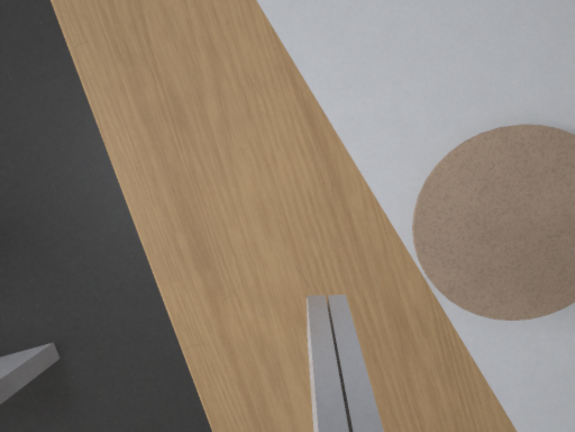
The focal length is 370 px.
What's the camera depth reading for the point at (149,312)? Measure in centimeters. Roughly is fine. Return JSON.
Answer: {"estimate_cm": 123}
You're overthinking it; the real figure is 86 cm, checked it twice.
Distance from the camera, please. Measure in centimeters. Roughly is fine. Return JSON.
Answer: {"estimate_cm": 86}
